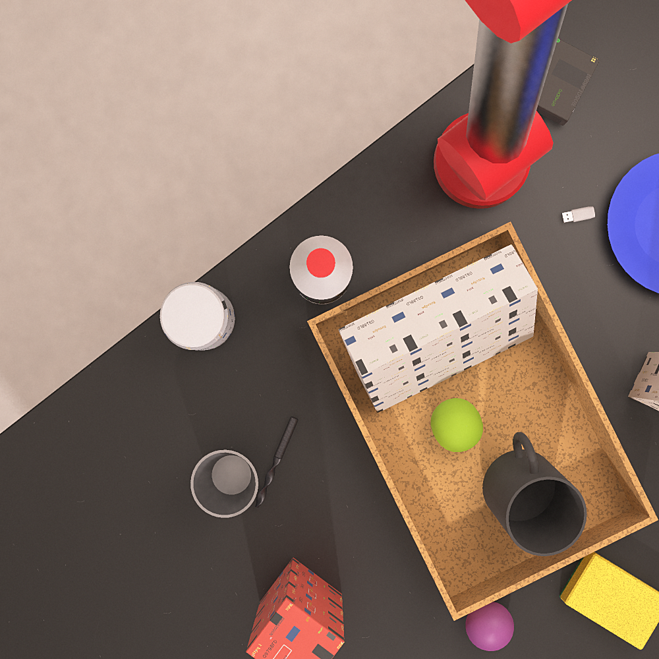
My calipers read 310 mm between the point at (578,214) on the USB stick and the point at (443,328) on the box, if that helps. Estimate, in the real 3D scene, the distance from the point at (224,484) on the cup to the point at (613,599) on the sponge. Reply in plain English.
The distance from the point at (224,484) on the cup to the point at (613,599) on the sponge is 529 mm.
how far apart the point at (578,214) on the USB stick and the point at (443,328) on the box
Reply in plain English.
The straight-line distance between the point at (578,214) on the USB stick and the point at (443,328) on the box is 310 mm.
